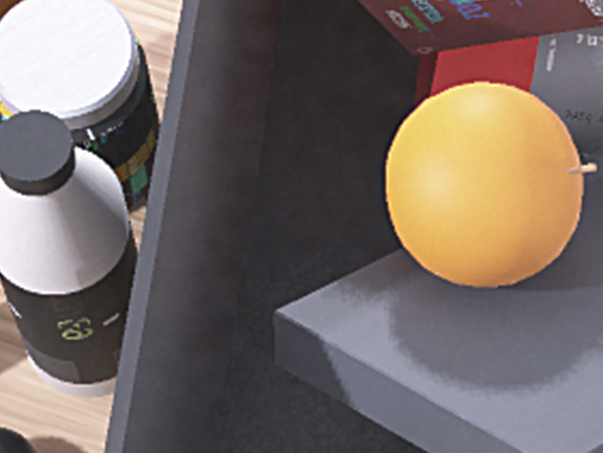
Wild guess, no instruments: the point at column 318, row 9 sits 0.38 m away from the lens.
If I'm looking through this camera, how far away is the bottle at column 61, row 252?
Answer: 1.035 m
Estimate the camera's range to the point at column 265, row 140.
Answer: 1.199 m
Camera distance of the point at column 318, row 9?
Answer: 1.227 m
